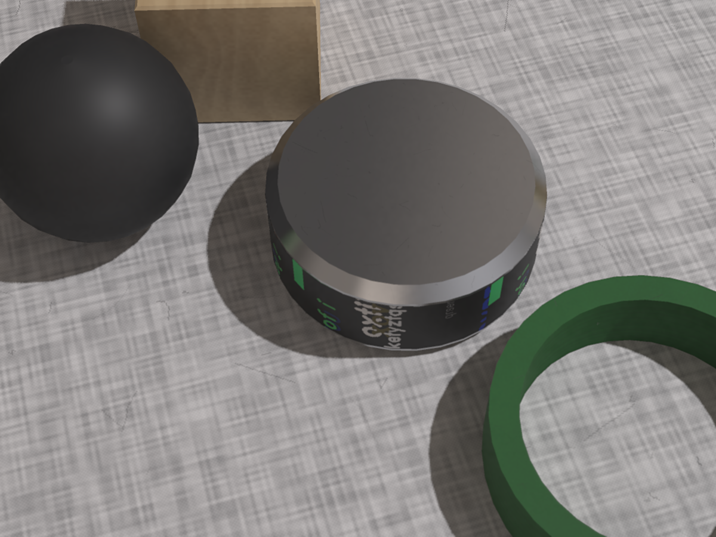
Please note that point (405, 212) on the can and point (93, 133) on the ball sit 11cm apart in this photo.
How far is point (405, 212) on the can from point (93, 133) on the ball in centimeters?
11cm
